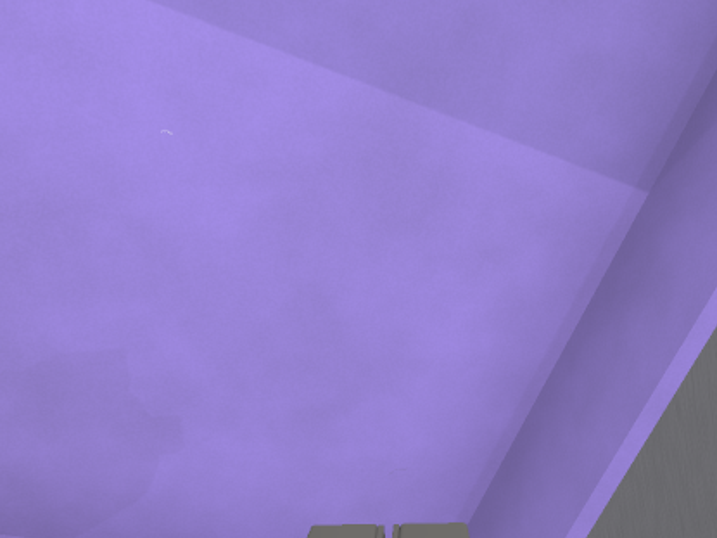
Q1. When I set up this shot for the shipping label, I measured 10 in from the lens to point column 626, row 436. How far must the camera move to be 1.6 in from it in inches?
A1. It works out to 8.4 in.

